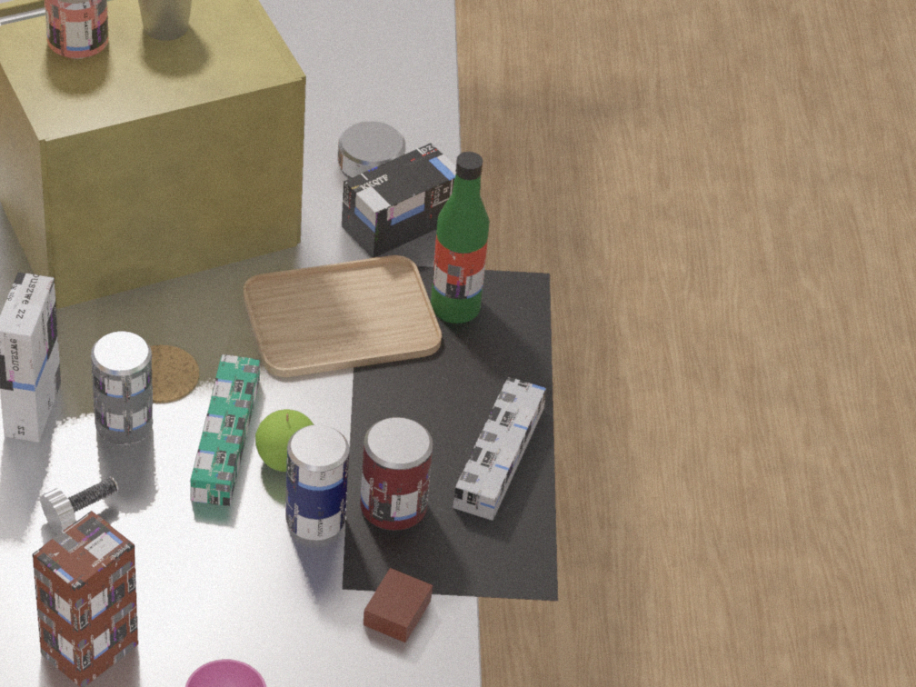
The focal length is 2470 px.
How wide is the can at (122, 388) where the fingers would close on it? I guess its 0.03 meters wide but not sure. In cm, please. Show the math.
Distance from the camera ≈ 272.1 cm
Endpoints: (93, 389), (152, 387)
Apparent span = √((152 - 93)² + (389 - 387)²) = 59 px
True span = distance from the camera × apparent span / focal length = 272.1 × 59 / 2470 = 6.5 cm
